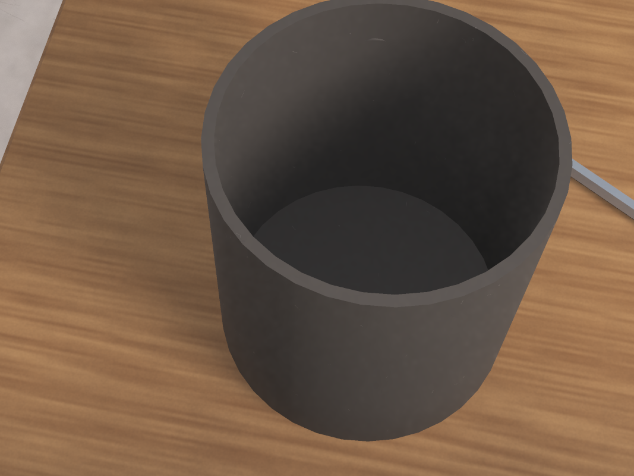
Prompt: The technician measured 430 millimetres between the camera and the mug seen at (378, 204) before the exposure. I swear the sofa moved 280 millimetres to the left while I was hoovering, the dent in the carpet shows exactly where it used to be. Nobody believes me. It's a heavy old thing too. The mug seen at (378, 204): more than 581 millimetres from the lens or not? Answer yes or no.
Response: No.

